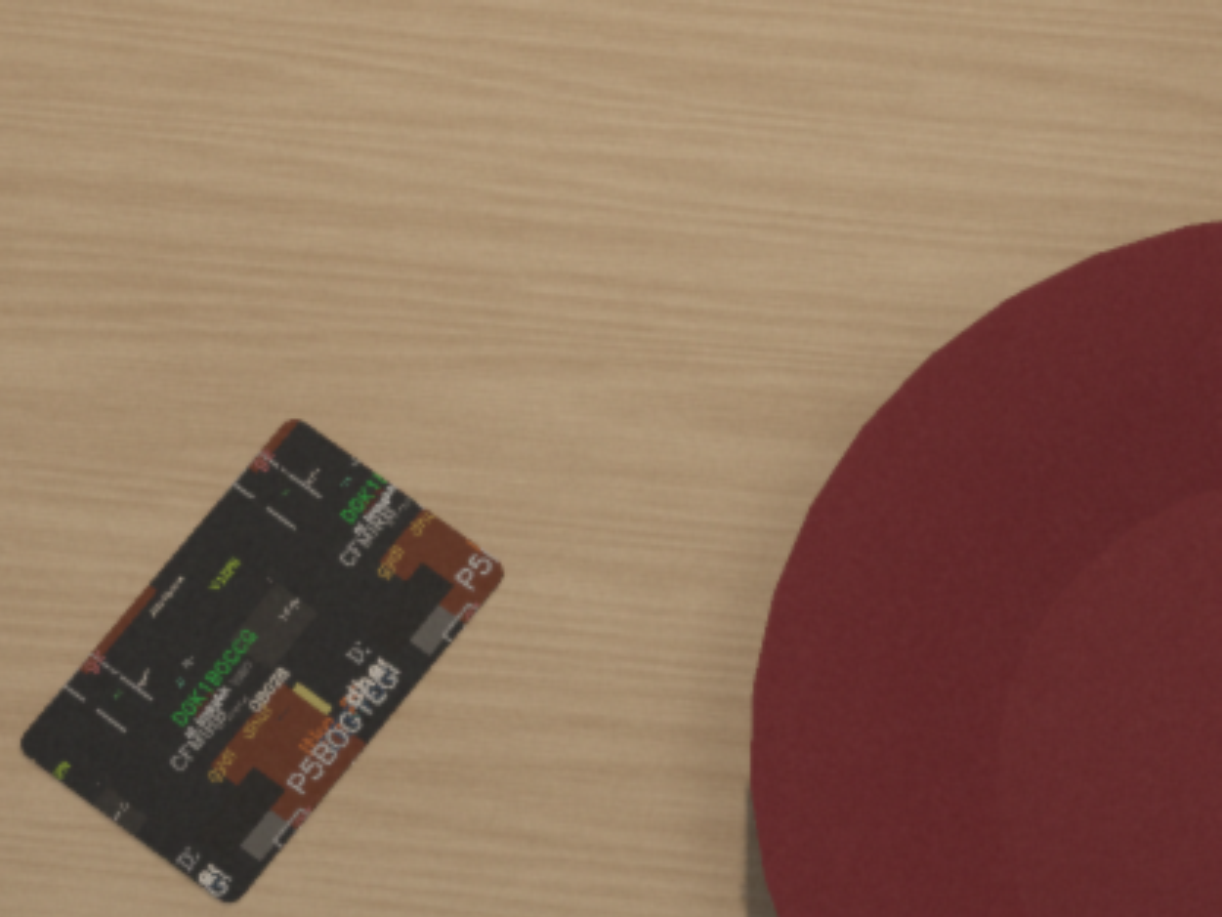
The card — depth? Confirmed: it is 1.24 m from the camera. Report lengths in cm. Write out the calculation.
Distance from the camera = 124.0 cm (your figure)
There's nothing to calculate: the depth is 124.0 cm.
